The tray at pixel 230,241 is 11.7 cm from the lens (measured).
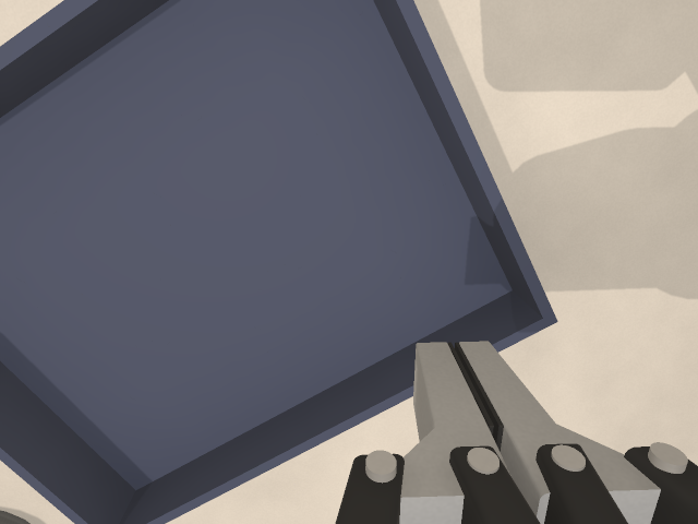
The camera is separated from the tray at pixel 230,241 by 11.7 cm.
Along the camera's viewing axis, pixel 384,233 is 11.9 cm out.
